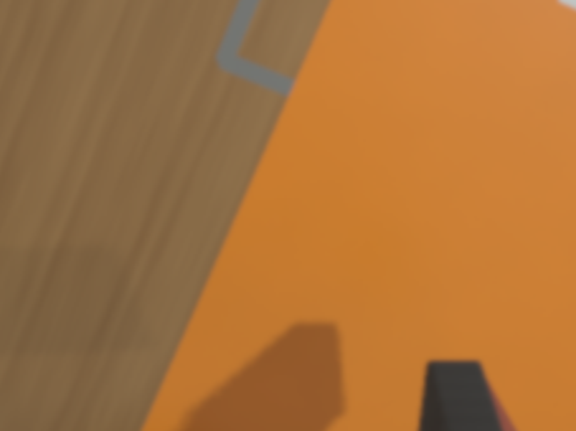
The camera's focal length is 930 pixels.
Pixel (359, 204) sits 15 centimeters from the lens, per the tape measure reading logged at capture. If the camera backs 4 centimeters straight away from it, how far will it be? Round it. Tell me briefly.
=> That comes to 19 centimeters.
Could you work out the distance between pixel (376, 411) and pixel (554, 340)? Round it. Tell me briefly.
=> I get 3 centimeters.
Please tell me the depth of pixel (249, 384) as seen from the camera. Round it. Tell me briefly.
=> It's 16 centimeters away.
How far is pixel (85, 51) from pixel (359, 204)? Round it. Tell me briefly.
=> It comes to 5 centimeters.
